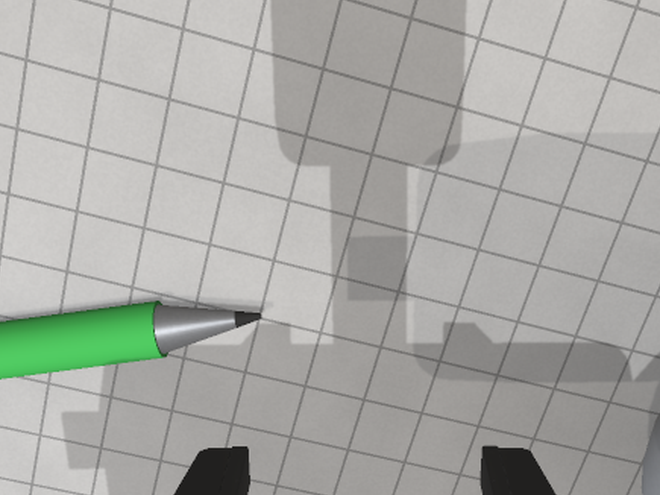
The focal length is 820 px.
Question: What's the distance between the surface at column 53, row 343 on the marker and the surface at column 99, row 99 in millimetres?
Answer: 52mm.

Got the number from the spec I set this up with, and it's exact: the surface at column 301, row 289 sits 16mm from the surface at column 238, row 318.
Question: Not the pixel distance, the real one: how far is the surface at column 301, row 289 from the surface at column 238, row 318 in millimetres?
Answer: 16mm.

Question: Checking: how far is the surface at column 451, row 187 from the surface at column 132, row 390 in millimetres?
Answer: 90mm.

